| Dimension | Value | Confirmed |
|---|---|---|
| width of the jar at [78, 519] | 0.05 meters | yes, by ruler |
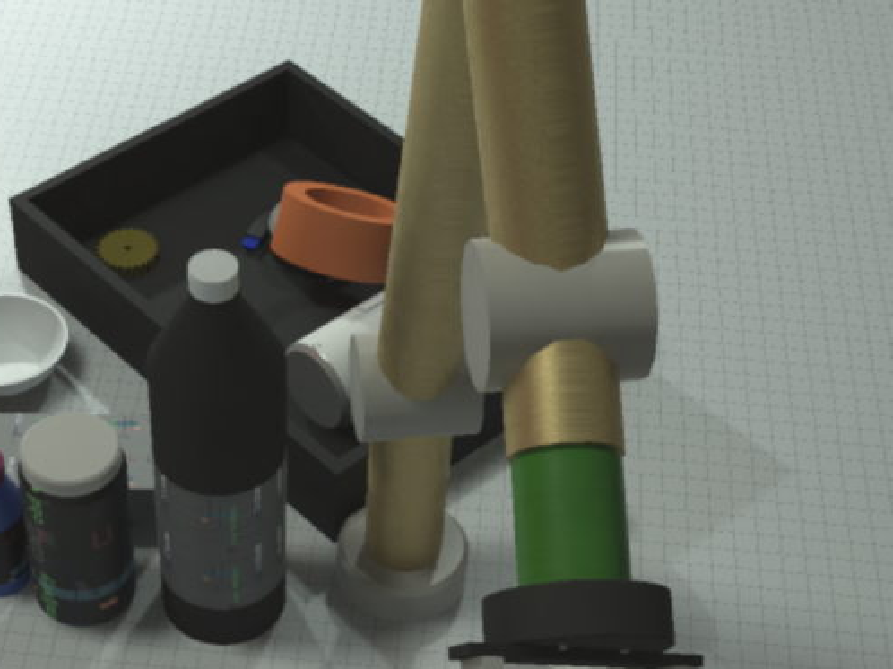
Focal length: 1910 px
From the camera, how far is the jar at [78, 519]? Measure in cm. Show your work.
True size ~ 5.0 cm, as given
Edge pixels: (26, 524), (129, 514)
Size in the image = sqrt((129 - 26)**2 + (524 - 514)**2) = 103 px
Distance = focal length * true size / size in the image = 1910 * 5.0 / 103 = 92.7 cm
